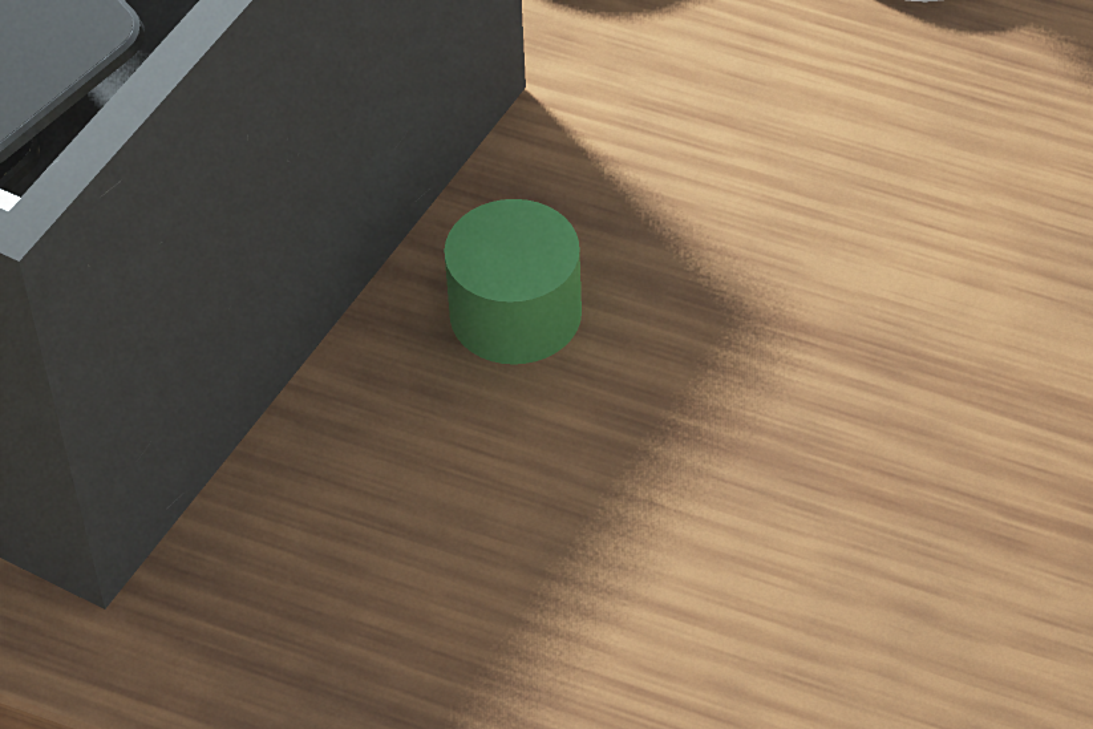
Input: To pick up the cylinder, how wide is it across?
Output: ~0.043 m.
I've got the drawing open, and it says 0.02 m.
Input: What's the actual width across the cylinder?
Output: 0.02 m.
